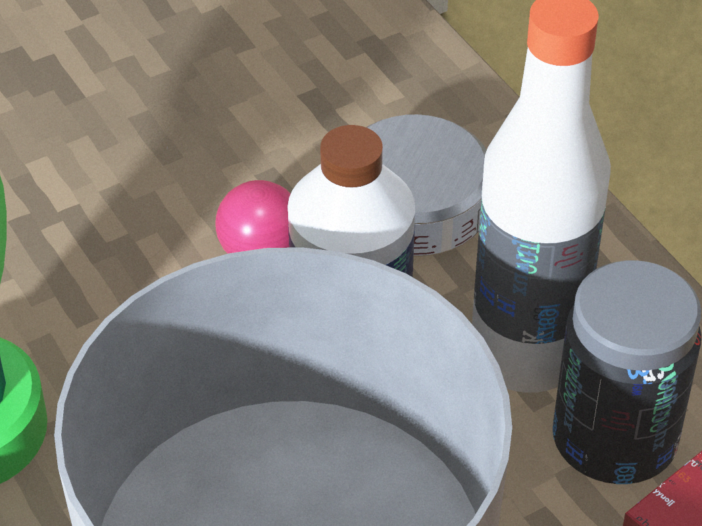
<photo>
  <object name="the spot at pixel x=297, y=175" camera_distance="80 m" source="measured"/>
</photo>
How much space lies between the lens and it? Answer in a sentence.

Roughly 1.079 m. The 80 m figure must have the wrong number or unit.

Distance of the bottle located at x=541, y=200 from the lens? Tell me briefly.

Estimated at 0.869 m.

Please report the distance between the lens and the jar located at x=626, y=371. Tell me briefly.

0.869 m from the camera.

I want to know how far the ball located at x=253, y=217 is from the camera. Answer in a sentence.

I'd estimate 0.998 m.

